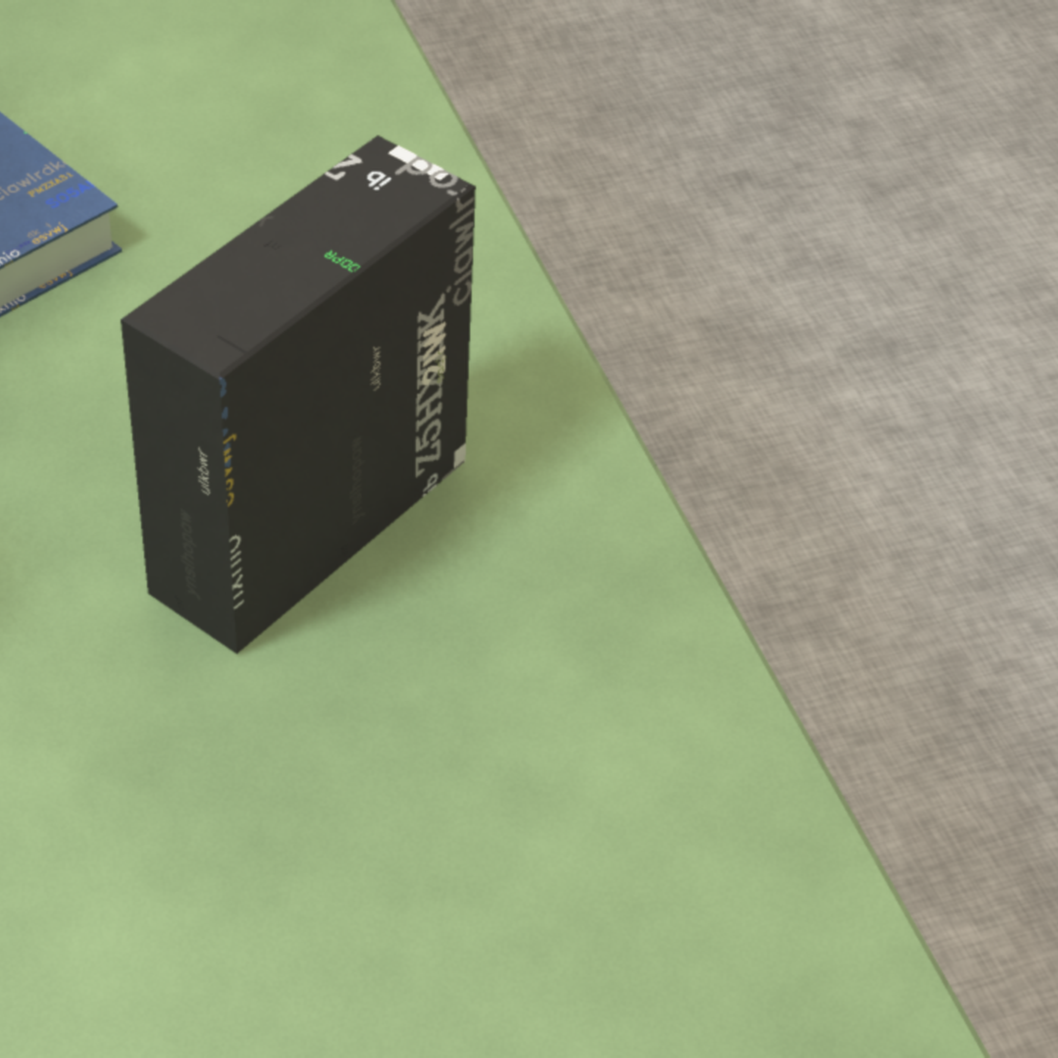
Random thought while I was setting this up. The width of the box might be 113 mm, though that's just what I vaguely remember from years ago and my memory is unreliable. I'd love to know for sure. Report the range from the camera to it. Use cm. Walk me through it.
True span ≈ 8.9 cm
Opposite edges: (141, 518), (472, 239)
Apparent span = √((472 - 141)² + (518 - 239)²) = 433 px
Focal length ≈ 2430 px
Depth = focal length × true span / apparent span = 2430 × 8.9 / 433 = 49.9 cm
